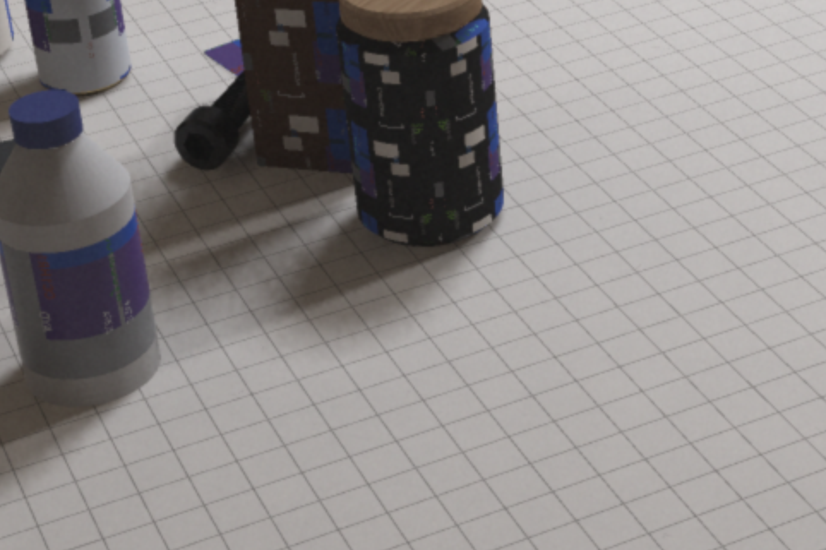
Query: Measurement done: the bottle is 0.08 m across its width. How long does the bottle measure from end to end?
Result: 0.194 m.
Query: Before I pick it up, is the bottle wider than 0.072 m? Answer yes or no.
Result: Yes.
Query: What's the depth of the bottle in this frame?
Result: Depth: 1.253 m.
